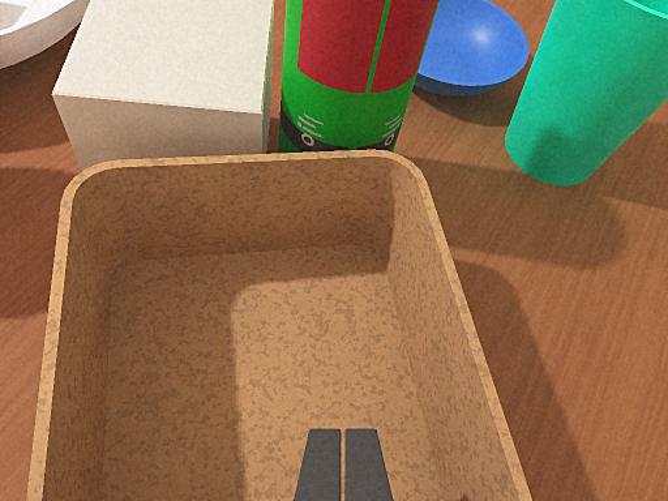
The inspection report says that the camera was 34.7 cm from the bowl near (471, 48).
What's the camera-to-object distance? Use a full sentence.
The bowl near (471, 48) has a depth from the camera of 34.7 cm.
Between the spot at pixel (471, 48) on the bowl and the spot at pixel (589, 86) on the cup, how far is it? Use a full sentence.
The straight-line distance between the spot at pixel (589, 86) on the cup and the spot at pixel (471, 48) on the bowl is 12.2 cm.
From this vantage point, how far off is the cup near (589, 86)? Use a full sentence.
The cup near (589, 86) has a depth from the camera of 24.1 cm.
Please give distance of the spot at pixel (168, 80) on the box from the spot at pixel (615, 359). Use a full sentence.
The distance from the spot at pixel (168, 80) on the box to the spot at pixel (615, 359) is 22.1 cm.
